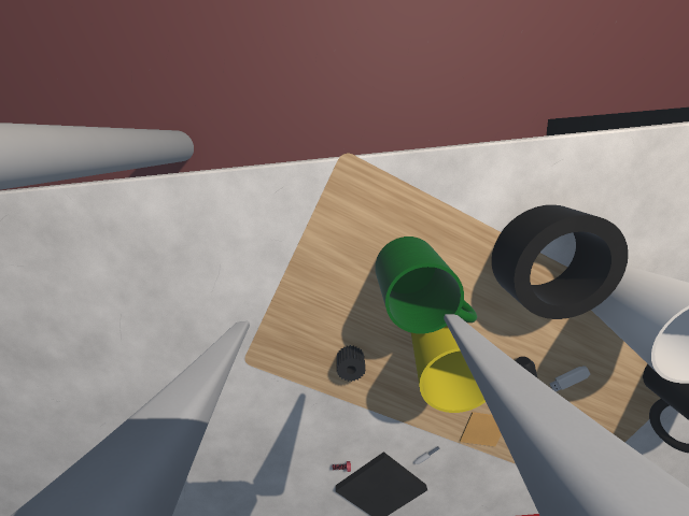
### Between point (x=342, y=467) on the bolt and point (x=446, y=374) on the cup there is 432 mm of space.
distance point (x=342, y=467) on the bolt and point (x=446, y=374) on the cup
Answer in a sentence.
Point (x=342, y=467) on the bolt and point (x=446, y=374) on the cup are 432 mm apart.

